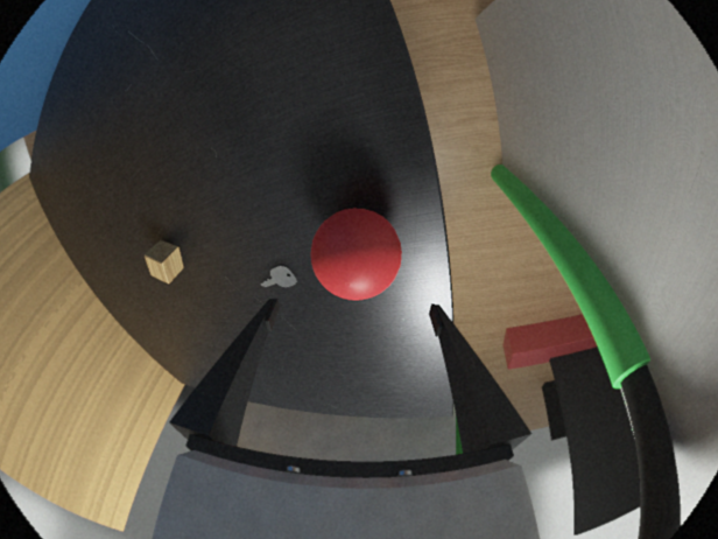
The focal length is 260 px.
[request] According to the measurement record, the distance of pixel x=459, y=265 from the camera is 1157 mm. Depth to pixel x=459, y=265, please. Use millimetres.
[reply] 1157 mm.
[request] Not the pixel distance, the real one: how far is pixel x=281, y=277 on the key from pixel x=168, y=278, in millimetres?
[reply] Around 116 mm.
